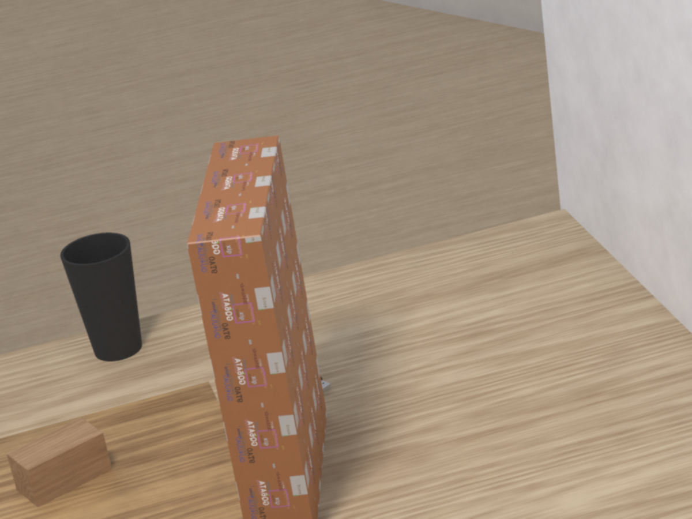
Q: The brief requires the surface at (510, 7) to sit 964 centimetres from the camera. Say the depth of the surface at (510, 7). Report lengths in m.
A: 4.56
